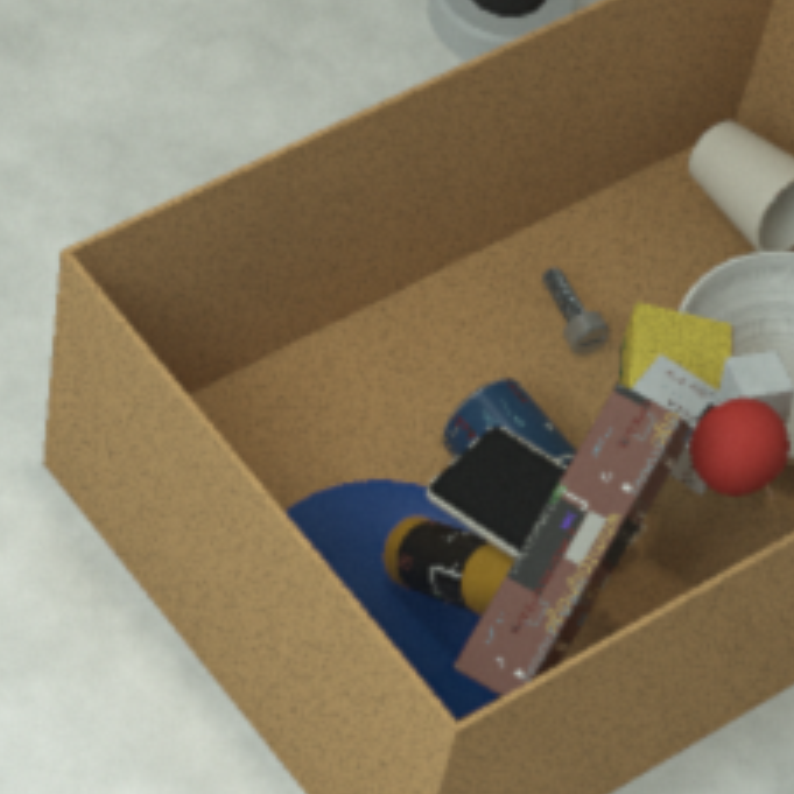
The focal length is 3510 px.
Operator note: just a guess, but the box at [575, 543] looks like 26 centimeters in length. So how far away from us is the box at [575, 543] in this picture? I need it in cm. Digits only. 211
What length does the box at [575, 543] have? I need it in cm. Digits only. 20
